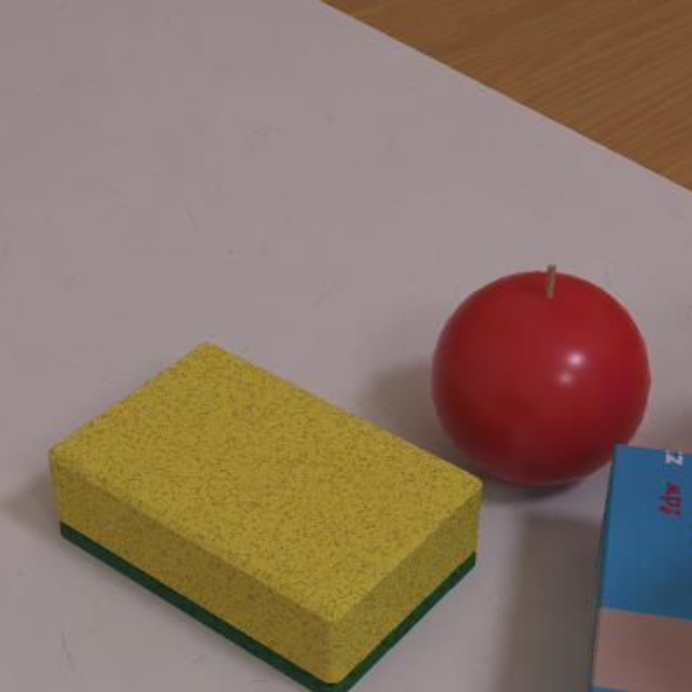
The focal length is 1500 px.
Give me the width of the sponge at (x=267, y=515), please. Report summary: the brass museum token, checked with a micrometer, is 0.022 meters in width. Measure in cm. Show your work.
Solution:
Depth ≈ 43.3 cm
Edge pixels: (194, 616), (327, 401)
Apparent size = √((327 - 194)² + (616 - 401)²) = 253 px
True size = depth × apparent size / focal length = 43.3 × 253 / 1500 = 7.3 cm
